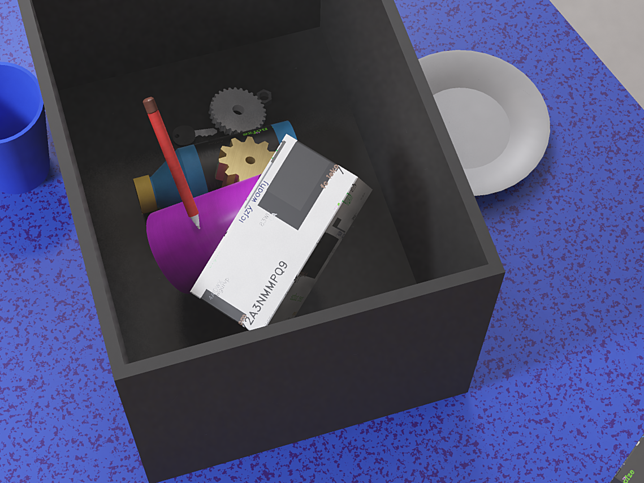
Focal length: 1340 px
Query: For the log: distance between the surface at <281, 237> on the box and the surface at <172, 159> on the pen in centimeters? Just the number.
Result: 11.9
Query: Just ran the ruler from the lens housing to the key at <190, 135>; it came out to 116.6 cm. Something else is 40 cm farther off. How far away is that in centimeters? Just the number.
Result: 156.6
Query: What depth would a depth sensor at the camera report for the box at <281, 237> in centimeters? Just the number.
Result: 92.7
